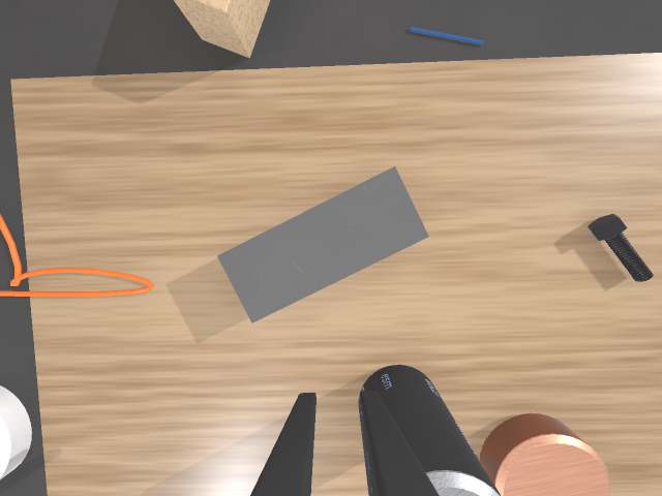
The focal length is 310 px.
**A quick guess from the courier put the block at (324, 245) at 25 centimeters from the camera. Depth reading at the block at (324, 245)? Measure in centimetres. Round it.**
22 centimeters

